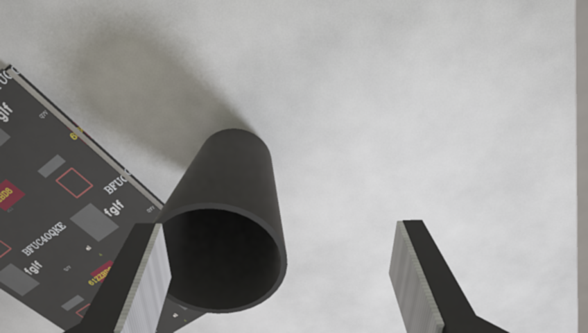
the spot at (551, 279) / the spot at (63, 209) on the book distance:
14.6 inches
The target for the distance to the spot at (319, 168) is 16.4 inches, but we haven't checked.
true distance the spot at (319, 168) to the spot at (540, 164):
5.9 inches
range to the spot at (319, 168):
11.6 inches
